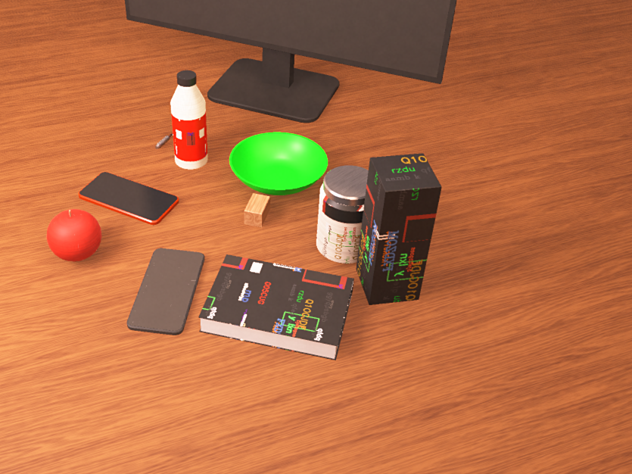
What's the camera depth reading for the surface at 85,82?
Around 1.442 metres.
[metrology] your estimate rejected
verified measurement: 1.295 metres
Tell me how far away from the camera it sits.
1.295 metres.
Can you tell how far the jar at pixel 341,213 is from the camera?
Around 0.929 metres.
